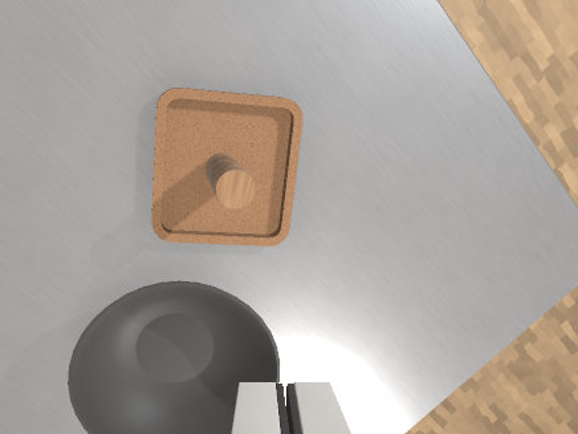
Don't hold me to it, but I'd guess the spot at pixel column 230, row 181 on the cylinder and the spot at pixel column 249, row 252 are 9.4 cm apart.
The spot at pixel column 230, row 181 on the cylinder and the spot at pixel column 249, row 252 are 12.4 cm apart.
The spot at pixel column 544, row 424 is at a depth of 185.2 cm.
